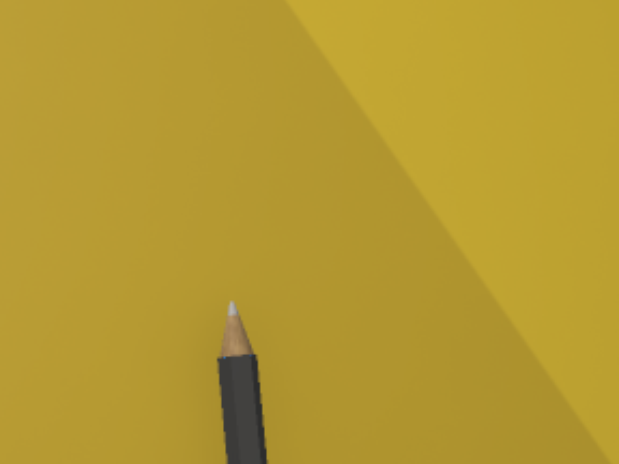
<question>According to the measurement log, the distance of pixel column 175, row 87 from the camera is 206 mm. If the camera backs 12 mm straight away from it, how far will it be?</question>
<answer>218 mm</answer>
